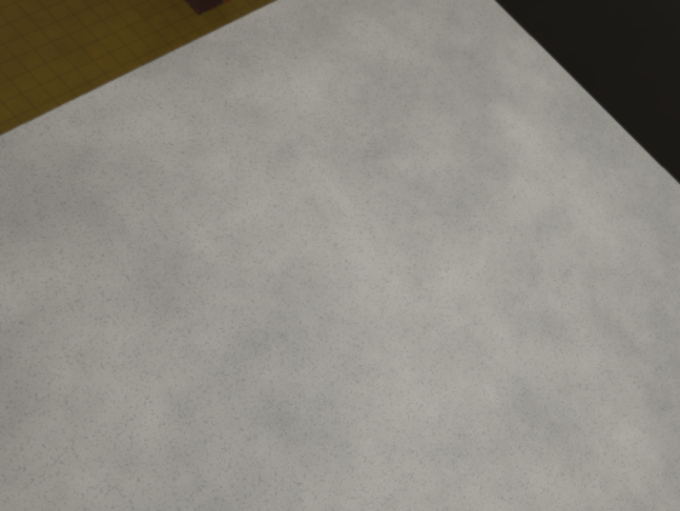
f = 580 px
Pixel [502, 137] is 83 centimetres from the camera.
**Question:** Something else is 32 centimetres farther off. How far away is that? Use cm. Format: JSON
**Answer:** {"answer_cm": 115}

